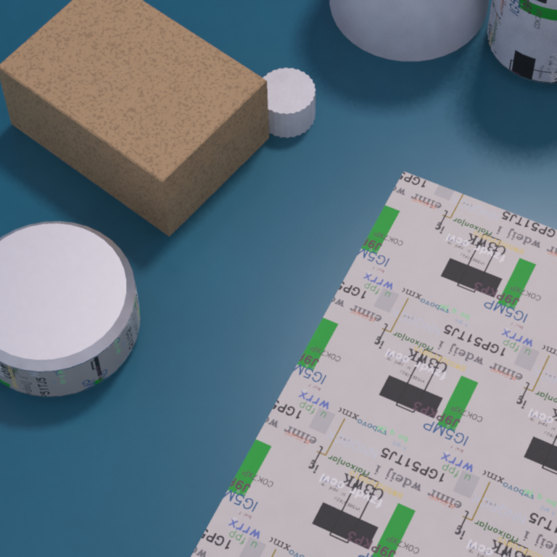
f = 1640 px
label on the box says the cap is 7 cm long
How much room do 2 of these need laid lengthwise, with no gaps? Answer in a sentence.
Going by the figure you gave, it's 14 cm.
